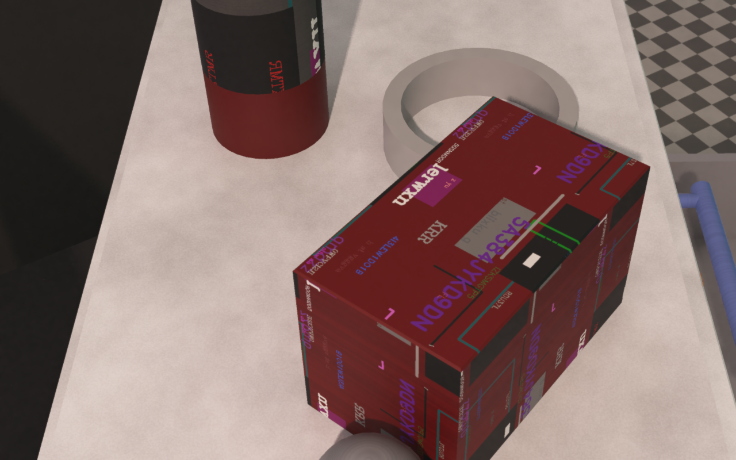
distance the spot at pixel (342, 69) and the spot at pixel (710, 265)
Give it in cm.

About 32.4 cm, straight-line.

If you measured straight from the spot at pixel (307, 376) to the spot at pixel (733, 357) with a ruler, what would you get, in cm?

Straight line: 38.4 cm.

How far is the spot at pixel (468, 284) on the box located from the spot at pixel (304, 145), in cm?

approx 19.2 cm

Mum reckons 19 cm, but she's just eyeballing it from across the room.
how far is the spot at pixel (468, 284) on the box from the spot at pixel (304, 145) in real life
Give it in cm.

About 19.2 cm, straight-line.

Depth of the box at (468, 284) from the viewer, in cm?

Approximately 35.9 cm.

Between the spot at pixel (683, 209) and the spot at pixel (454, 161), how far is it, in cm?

Approximately 38.9 cm.

